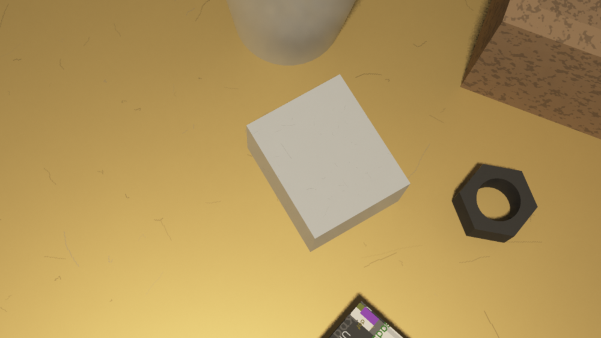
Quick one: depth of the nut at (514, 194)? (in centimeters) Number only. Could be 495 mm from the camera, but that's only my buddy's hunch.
39.6

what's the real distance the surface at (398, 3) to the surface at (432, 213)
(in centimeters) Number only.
11.3

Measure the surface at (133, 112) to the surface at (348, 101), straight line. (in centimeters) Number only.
11

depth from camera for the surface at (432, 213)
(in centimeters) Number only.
40.2

